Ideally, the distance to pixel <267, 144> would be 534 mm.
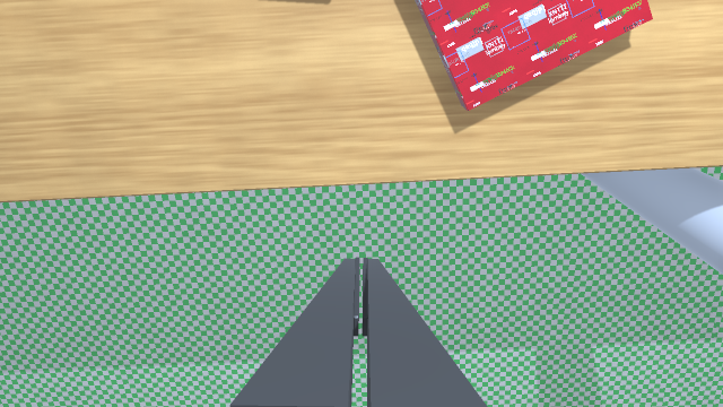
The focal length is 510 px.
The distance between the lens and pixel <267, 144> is 460 mm.
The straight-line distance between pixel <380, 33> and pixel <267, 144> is 139 mm.
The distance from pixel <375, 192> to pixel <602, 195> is 580 mm.
